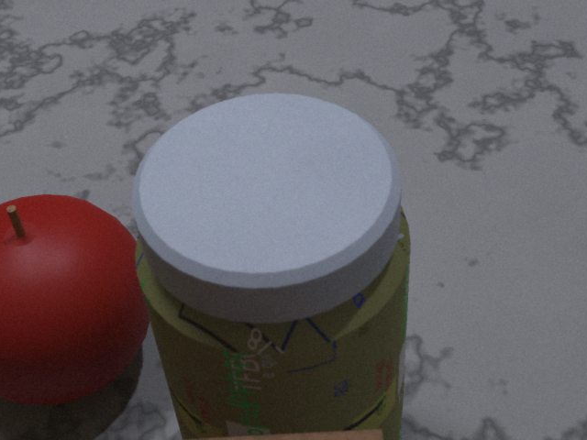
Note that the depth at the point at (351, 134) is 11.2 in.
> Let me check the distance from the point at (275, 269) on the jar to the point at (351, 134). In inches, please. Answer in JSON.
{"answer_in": 2.1}
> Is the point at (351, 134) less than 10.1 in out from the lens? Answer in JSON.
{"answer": false}
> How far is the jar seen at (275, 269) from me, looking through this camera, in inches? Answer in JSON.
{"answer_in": 9.9}
